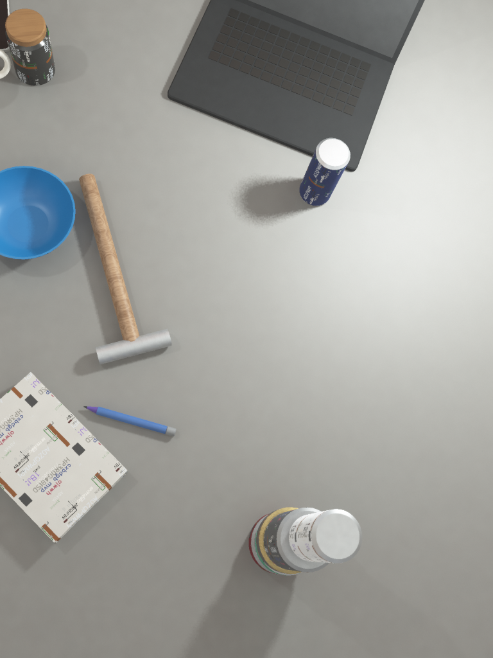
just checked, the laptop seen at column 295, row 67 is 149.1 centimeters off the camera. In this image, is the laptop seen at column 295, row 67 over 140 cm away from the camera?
yes
